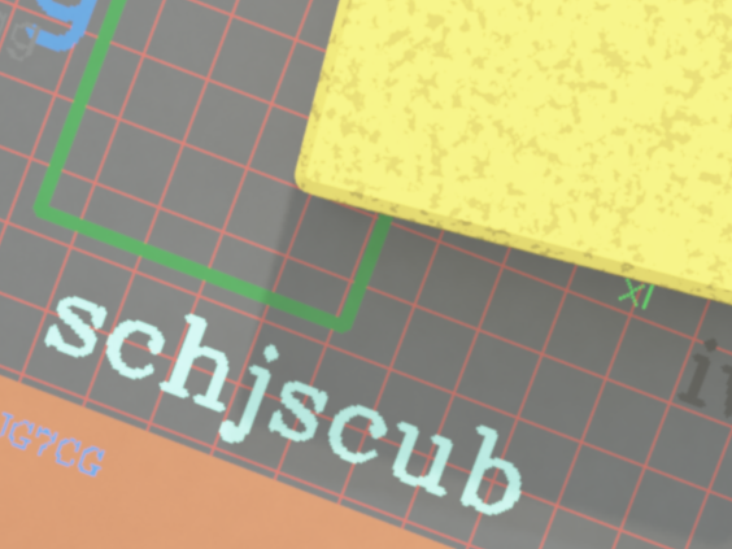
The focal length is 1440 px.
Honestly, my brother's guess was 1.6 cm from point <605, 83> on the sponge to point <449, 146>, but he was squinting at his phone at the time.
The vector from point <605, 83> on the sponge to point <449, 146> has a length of 2.6 cm.
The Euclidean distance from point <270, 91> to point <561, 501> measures 8.9 cm.
